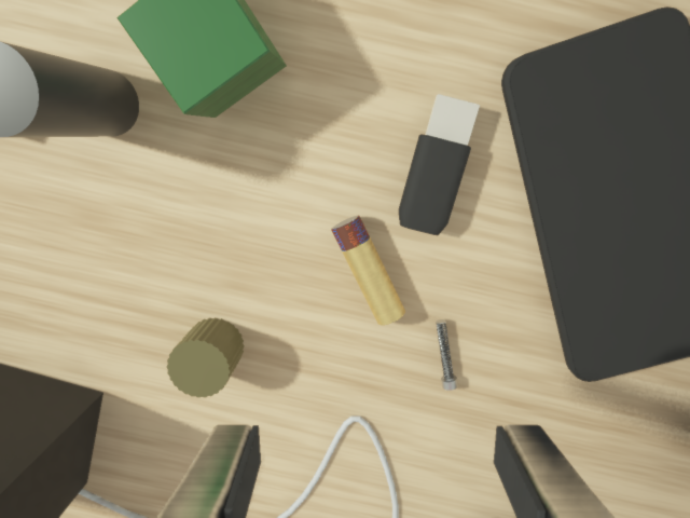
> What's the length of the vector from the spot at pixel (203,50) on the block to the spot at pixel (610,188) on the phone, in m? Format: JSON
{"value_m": 0.172}
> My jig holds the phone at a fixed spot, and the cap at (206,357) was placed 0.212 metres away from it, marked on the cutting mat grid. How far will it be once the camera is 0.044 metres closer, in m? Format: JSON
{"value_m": 0.168}
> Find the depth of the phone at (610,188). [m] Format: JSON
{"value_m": 0.205}
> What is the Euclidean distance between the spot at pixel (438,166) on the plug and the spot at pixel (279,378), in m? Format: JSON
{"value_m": 0.129}
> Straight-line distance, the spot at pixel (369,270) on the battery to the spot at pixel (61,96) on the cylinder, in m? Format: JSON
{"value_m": 0.131}
